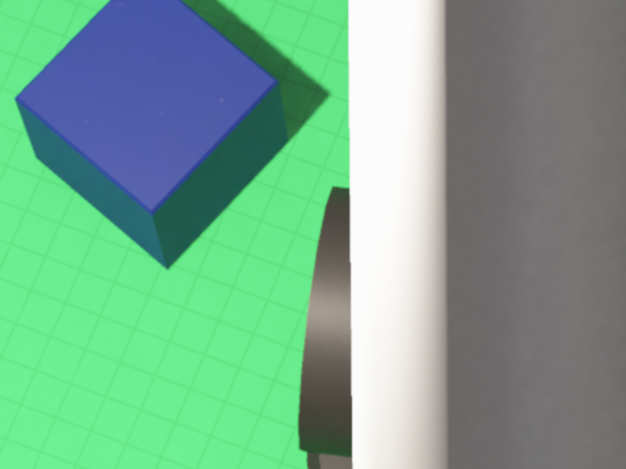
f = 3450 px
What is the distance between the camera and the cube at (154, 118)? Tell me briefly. I'd say 103.6 cm.
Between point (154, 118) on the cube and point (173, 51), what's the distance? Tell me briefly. I'd say 2.2 cm.
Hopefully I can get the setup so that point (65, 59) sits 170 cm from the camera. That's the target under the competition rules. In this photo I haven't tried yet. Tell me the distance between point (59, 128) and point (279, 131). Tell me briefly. About 7.6 cm, straight-line.
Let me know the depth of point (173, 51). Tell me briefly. Roughly 104.2 cm.
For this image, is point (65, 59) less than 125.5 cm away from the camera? yes
